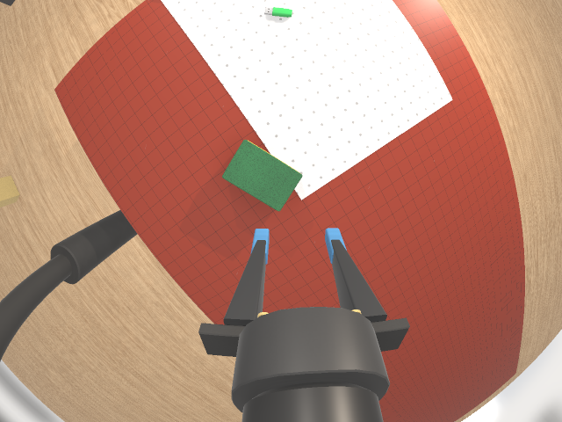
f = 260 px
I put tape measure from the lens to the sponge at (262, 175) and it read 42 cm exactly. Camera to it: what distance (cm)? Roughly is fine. 42
